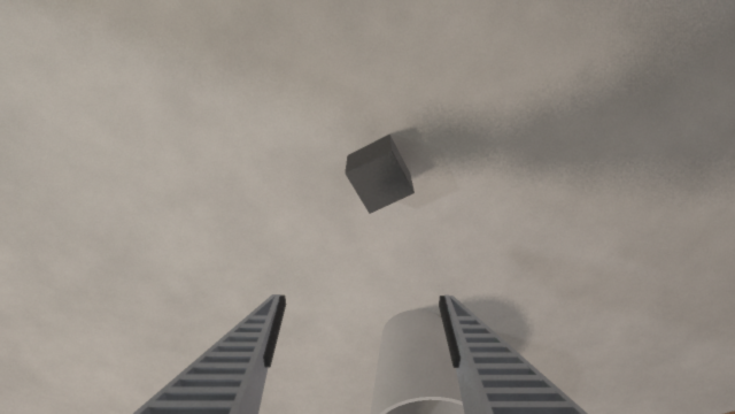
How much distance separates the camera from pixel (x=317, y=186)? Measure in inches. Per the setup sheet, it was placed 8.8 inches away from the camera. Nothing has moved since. 8.8 inches
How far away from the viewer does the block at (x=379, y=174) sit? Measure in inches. 7.6 inches
